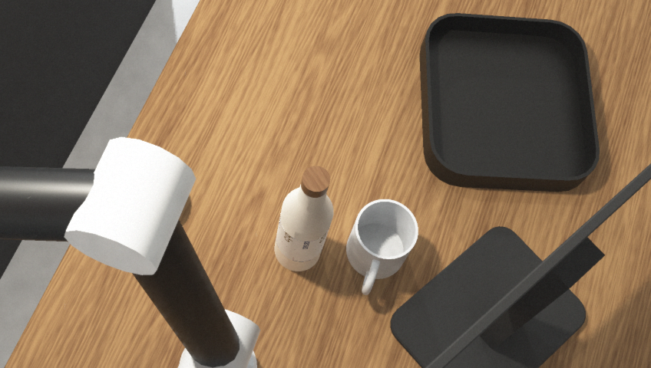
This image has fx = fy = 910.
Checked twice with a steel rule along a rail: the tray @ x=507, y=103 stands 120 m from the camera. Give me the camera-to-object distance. Roughly 1.292 m. The 120 m figure must have the wrong number or unit.
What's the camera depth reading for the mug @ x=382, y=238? About 1.19 m.
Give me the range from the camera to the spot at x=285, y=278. About 1.158 m.
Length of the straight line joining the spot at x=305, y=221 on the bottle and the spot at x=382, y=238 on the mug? About 0.197 m.
